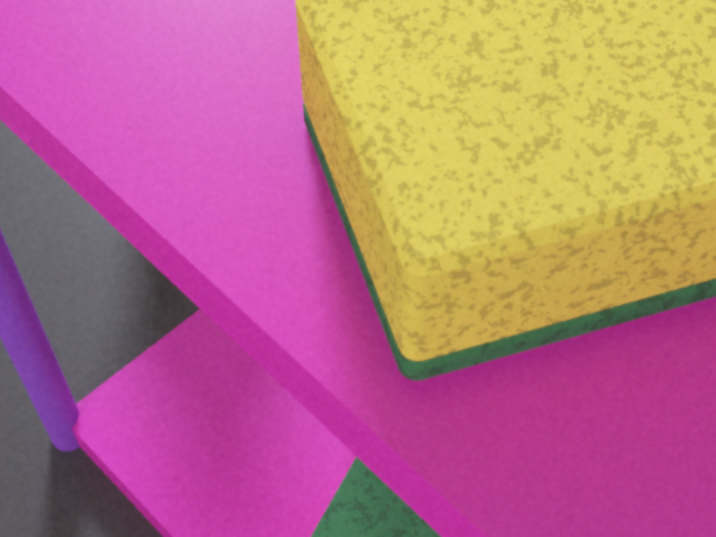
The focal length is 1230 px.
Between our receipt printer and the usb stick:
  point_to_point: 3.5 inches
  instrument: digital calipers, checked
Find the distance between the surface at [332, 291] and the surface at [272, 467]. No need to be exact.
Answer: approx. 10 inches
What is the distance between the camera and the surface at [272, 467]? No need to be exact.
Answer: approx. 18 inches
